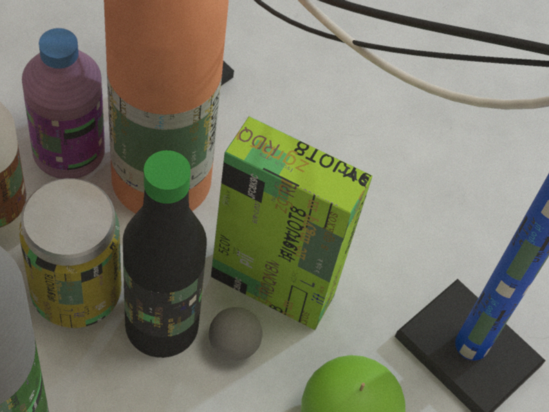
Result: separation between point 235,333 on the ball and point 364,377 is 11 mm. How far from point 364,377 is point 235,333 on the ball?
It looks closer to 10.9 cm, so I'd double-check that 11 mm.
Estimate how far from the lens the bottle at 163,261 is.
roughly 78.2 cm
